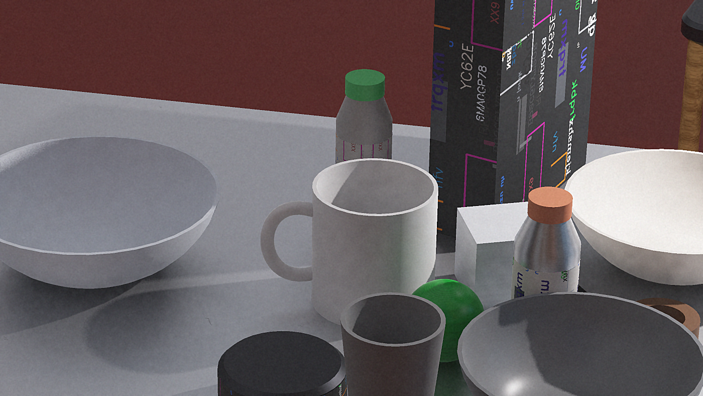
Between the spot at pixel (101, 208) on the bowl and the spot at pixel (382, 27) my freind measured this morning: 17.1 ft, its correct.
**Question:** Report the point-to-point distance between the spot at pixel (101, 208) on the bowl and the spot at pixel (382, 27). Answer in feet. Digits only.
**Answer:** 17.1

